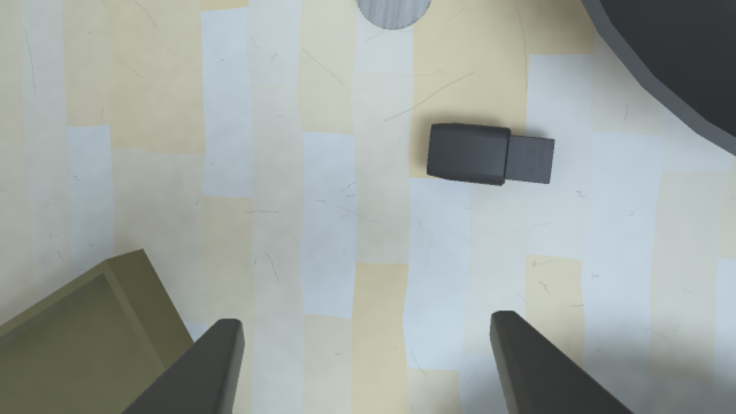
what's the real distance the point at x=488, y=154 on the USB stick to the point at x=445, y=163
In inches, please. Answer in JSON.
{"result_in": 0.5}

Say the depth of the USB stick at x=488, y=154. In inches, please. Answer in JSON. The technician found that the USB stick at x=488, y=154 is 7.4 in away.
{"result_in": 7.4}

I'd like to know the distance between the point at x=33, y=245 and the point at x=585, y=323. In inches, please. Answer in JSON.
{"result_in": 7.2}

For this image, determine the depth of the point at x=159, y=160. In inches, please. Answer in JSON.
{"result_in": 8.9}

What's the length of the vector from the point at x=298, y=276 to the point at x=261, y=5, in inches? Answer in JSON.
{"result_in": 3.3}

